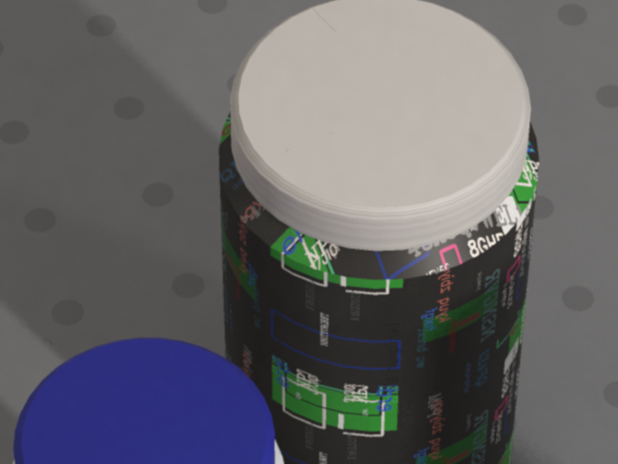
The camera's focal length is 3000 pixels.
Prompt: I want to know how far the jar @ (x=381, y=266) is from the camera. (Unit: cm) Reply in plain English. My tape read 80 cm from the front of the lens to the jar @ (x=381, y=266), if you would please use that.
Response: The jar @ (x=381, y=266) is at a depth of 80 cm.

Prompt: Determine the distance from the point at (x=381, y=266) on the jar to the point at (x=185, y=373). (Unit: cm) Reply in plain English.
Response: The distance from the point at (x=381, y=266) on the jar to the point at (x=185, y=373) is 5.9 cm.

